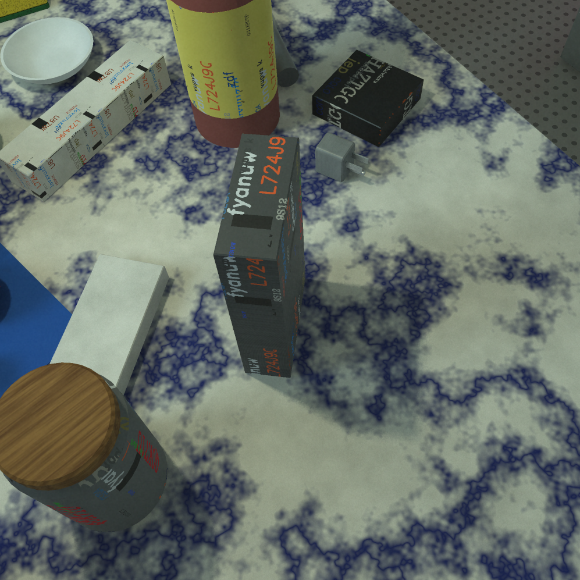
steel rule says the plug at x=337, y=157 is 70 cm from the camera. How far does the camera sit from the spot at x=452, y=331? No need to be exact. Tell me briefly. 63 cm.
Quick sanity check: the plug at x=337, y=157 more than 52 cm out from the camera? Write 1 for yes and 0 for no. 1
